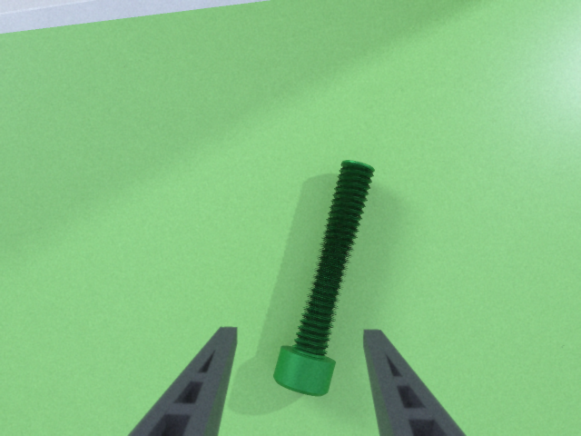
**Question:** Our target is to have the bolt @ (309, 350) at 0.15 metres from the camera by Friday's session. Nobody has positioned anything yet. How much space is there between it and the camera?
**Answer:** The depth is 0.23 metres.

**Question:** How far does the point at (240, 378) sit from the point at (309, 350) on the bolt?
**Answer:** That's roughly 0.037 metres.

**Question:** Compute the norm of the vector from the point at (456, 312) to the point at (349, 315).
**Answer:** approx 0.051 metres

